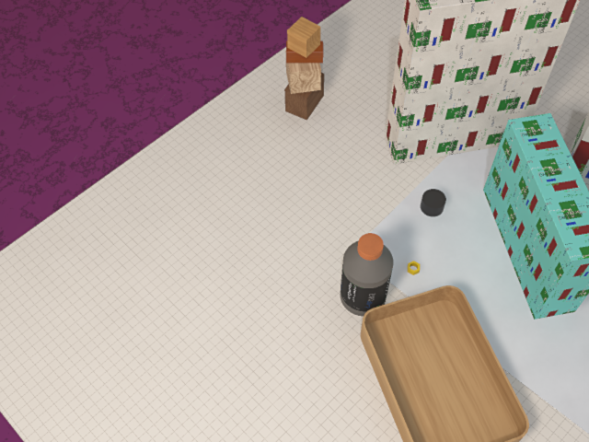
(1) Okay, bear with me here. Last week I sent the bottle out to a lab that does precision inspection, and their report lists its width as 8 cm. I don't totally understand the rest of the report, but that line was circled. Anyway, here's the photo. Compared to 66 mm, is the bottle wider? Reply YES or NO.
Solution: YES
